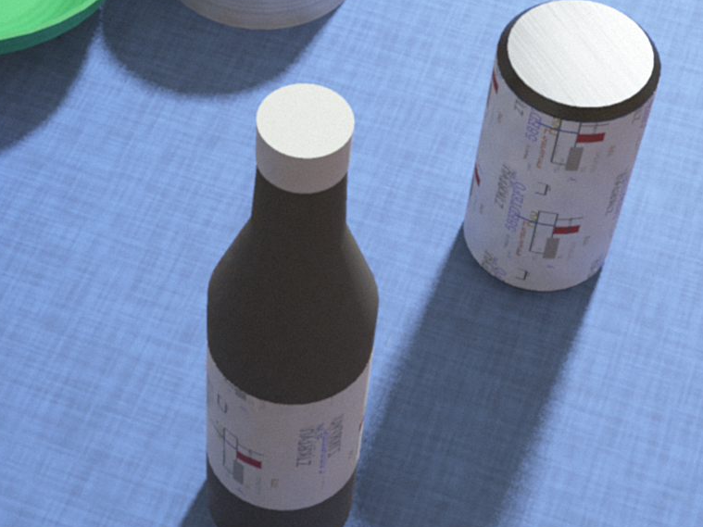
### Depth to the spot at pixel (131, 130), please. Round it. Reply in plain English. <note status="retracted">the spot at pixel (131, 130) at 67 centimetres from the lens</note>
It's roughly 86 centimetres from the lens.

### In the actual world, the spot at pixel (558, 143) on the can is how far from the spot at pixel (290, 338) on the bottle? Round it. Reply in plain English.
Around 17 centimetres.

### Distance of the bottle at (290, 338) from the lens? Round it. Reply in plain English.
It's 61 centimetres away.

